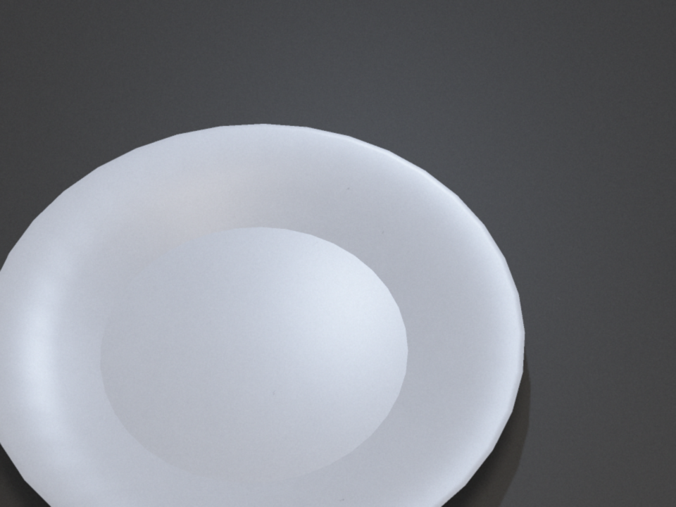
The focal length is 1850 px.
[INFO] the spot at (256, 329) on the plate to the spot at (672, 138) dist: 22.6 cm
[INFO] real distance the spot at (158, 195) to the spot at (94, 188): 2.9 cm
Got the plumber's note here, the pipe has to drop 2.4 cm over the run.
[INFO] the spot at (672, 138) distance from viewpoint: 88.6 cm
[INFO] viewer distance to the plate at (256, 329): 81.5 cm
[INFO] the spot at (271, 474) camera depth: 77.2 cm
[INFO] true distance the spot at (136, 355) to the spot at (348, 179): 13 cm
